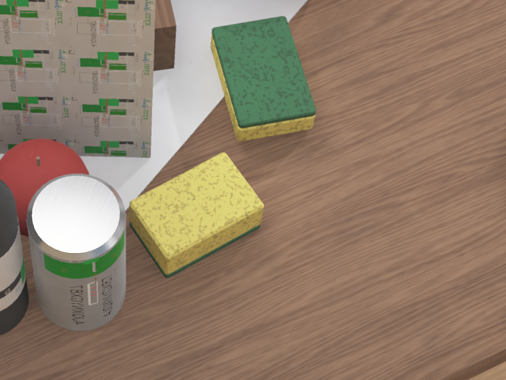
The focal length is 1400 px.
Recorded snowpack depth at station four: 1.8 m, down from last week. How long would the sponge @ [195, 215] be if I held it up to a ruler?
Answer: 0.09 m
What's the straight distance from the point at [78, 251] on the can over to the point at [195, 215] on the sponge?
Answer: 0.14 m
